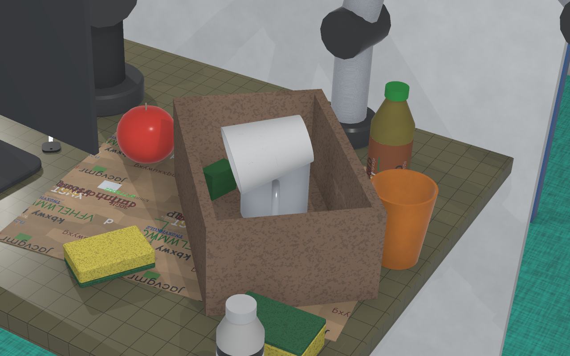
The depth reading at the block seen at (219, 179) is 50.6 inches.
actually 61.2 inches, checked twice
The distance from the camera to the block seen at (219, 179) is 61.2 inches.
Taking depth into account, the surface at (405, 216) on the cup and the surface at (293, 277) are 7.1 inches apart.
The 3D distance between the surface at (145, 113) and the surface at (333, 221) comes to 18.3 inches.
